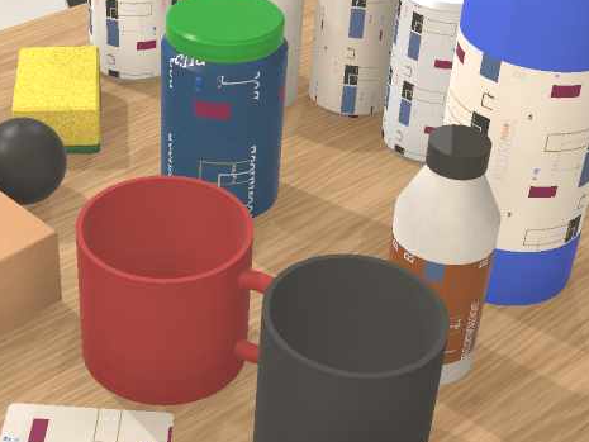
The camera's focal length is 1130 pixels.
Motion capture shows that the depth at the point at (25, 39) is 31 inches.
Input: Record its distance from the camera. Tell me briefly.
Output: Depth: 31 inches.
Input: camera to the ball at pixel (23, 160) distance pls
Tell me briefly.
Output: 23.5 inches.
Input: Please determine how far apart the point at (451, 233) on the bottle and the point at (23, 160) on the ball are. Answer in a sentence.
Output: It comes to 9.5 inches.
